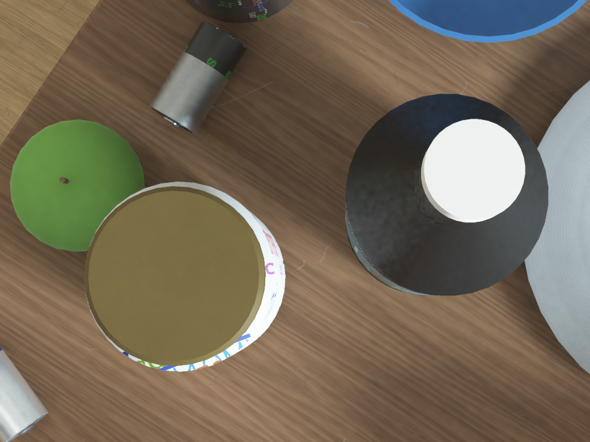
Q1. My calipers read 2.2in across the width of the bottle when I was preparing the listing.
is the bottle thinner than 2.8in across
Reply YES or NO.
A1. YES

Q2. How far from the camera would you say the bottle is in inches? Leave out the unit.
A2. 12.8

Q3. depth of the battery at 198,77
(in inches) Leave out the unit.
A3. 20.9

